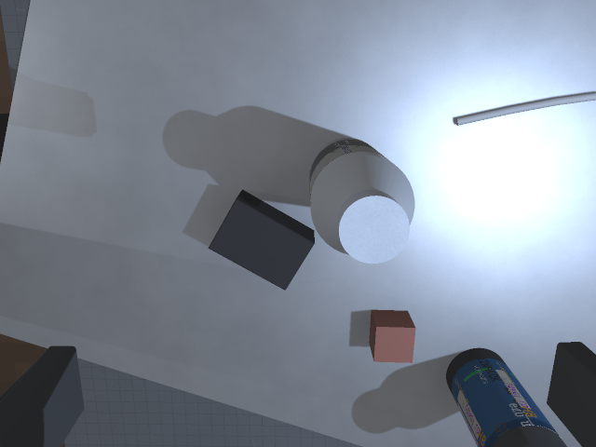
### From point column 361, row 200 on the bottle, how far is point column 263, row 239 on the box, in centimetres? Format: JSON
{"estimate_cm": 13.2}

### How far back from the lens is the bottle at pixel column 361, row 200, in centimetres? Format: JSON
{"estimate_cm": 19.9}

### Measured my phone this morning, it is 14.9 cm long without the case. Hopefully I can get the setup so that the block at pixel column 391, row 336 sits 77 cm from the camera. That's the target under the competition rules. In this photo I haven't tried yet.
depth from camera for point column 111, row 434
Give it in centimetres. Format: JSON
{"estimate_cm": 40.4}

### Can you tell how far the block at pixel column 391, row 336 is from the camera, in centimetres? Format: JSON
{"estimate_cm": 34.3}

